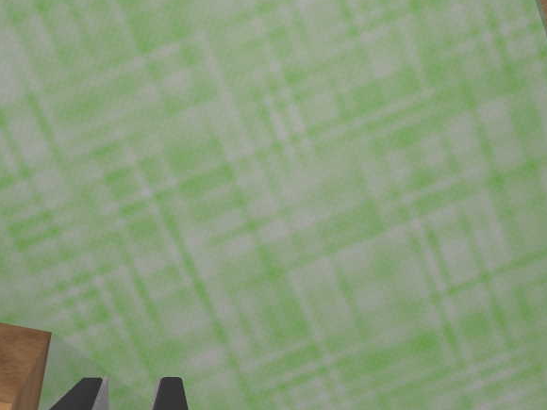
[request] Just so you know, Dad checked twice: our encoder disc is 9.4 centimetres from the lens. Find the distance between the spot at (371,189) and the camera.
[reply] Approximately 17.2 centimetres
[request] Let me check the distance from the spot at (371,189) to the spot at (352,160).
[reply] Approximately 0.8 centimetres
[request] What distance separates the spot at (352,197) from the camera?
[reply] Approximately 17.2 centimetres
